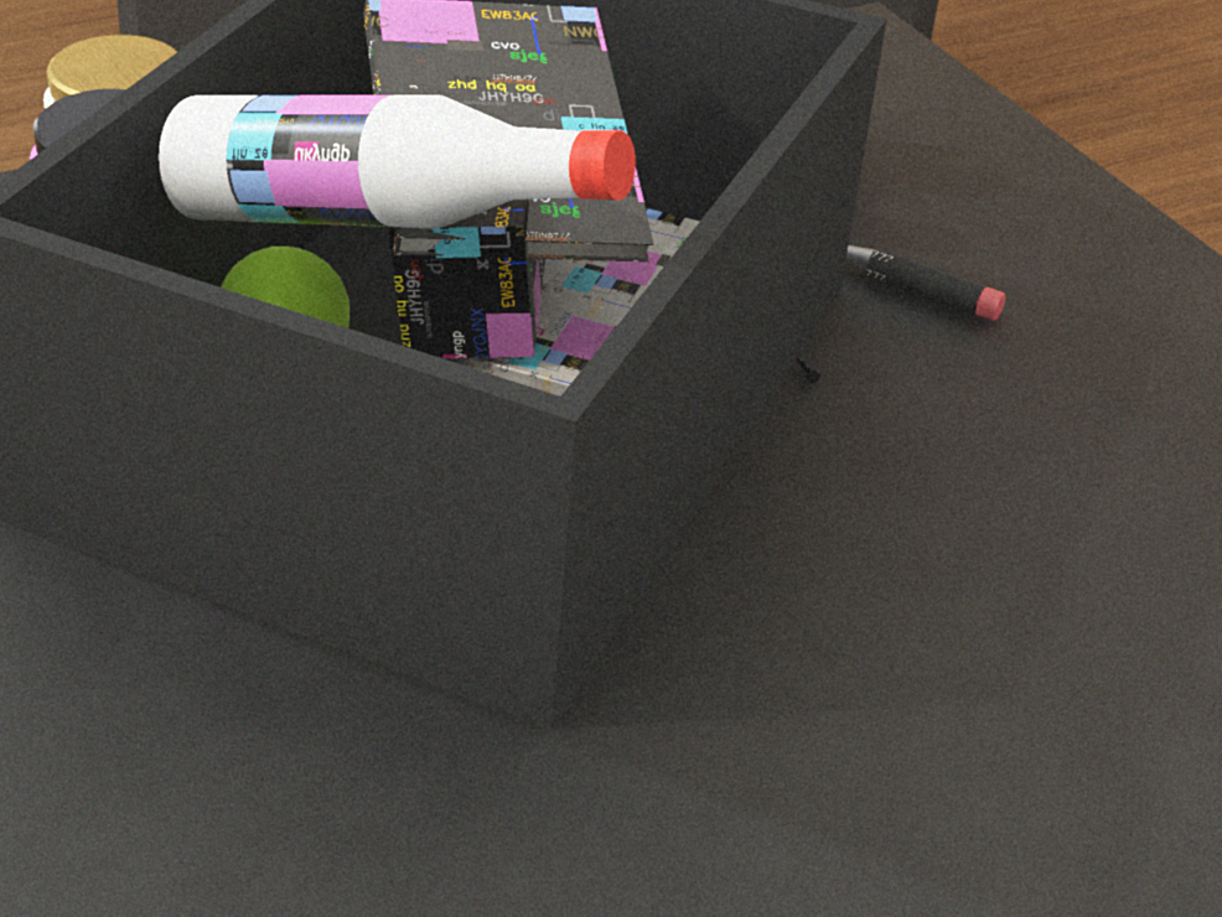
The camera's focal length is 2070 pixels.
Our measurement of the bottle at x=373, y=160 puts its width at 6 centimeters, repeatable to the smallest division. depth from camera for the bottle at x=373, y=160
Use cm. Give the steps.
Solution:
Actual size = 6.0 cm (your figure)
Edges: (397, 96), (397, 226)
Size in pixels = 226 − 96 = 130 px
Distance from the camera = focal length × actual size ÷ size in pixels = 2070 × 6.0 ÷ 130 = 95.5 cm
